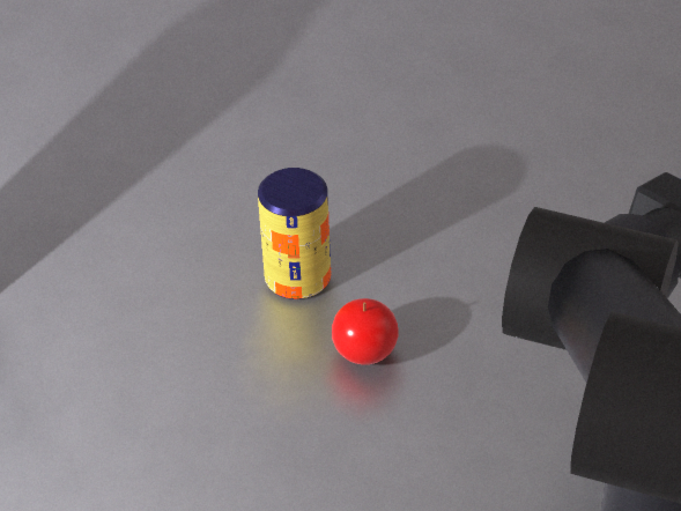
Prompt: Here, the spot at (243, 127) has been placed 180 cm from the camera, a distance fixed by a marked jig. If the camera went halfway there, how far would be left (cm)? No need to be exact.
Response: 90 cm

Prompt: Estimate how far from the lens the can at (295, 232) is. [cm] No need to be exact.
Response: 155 cm

